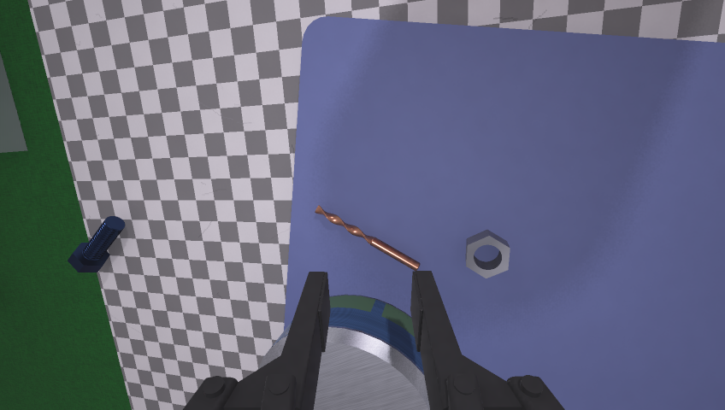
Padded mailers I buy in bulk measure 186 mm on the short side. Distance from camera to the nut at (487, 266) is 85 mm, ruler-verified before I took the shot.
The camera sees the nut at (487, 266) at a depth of 85 mm.
